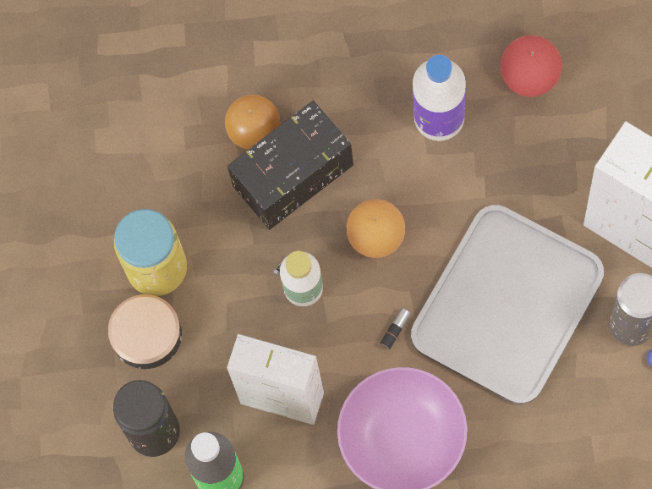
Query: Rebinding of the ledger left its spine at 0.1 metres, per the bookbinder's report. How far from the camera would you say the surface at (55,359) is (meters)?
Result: 2.71 metres
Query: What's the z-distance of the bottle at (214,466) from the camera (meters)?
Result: 2.51 metres
